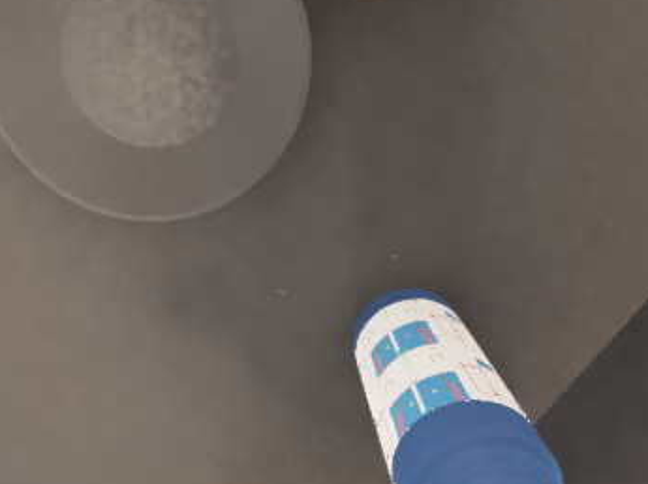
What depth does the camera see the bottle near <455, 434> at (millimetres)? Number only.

258

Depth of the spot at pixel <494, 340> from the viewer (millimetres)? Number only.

404

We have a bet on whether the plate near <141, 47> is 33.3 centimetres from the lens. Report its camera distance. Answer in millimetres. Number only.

323

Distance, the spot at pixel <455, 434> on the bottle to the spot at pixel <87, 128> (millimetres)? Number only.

234

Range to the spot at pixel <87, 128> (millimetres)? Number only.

331

